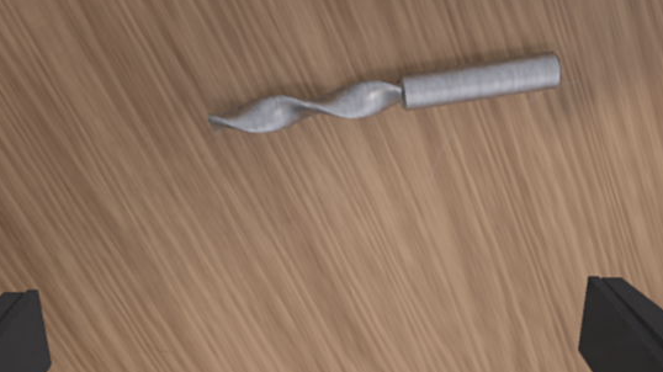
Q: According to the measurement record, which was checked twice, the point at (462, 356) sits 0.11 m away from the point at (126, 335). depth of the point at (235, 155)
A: About 0.188 m
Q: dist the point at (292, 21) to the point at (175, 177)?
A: About 0.057 m
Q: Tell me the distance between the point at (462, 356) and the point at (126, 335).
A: 0.11 m
